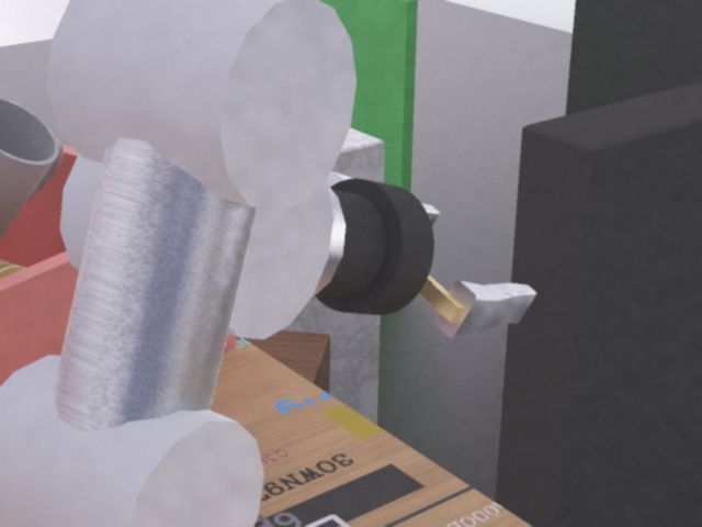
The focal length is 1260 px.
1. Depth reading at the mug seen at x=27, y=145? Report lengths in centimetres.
87 cm
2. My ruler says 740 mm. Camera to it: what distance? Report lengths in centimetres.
74 cm
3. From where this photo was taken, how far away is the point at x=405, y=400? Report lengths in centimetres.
230.8 cm
